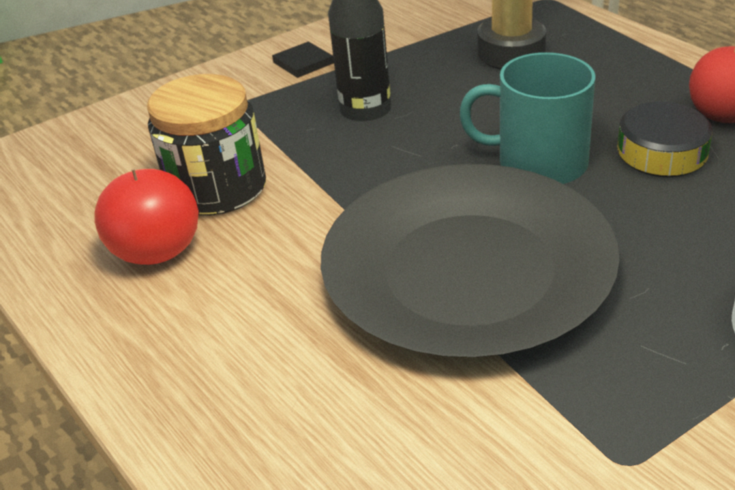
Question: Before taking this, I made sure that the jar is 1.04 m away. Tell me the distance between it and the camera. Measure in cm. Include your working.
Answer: Distance from the camera ≈ 104.0 cm (given)
No estimate is needed, so the answer is 104.0 cm.
